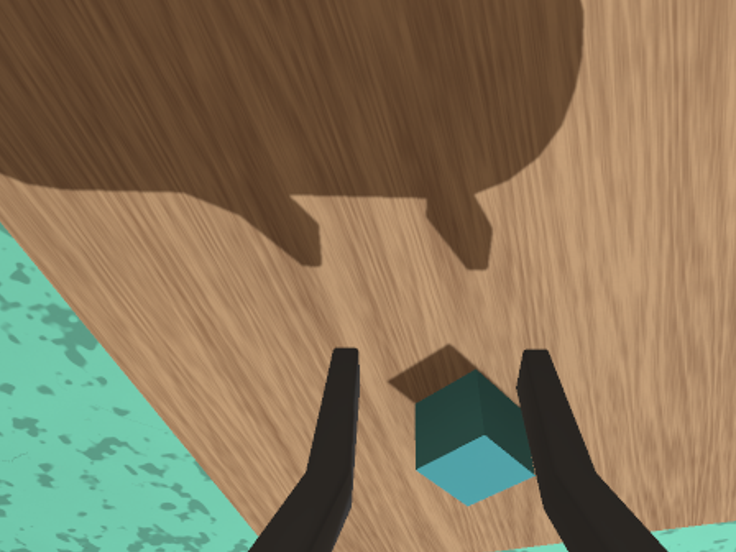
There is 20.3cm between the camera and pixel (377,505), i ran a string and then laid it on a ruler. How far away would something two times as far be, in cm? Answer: 40.6cm.
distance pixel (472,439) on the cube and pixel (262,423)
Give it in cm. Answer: 6.9cm.
